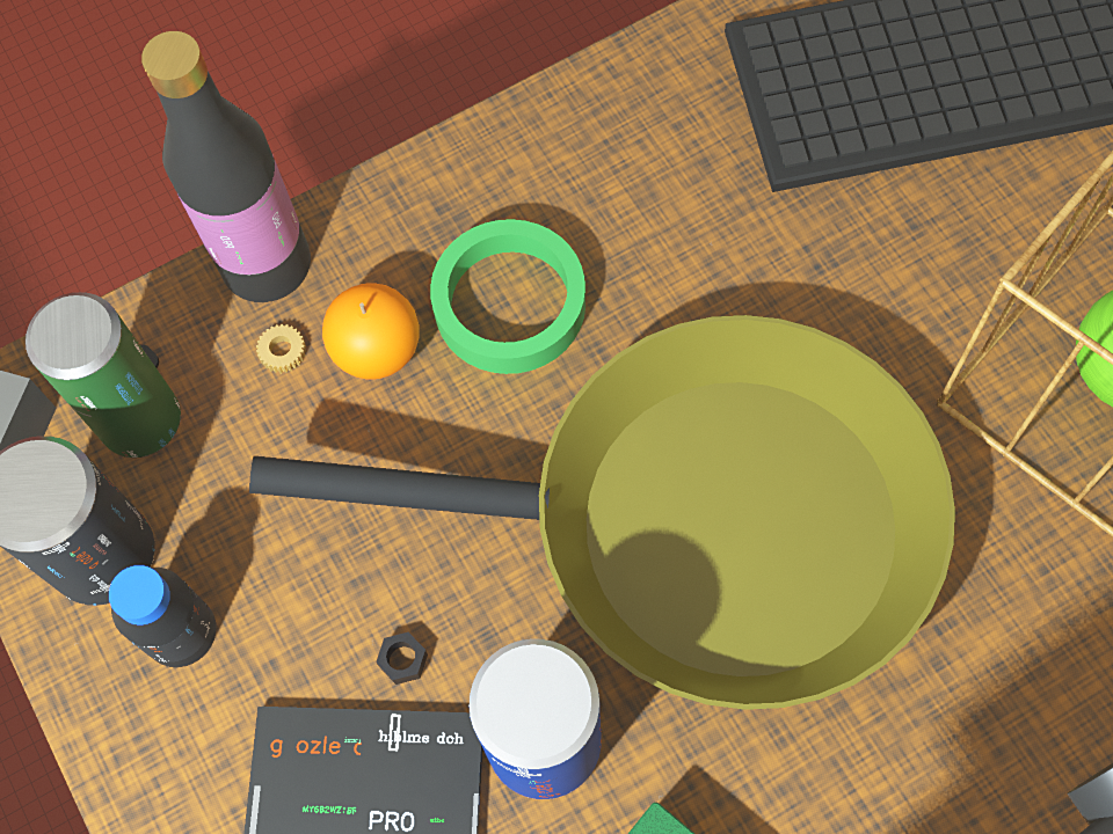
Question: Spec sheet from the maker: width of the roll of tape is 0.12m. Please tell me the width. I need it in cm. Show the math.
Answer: Physical size ≈ 12.0 cm, as given
There's nothing to calculate: the width is 12.0 cm.
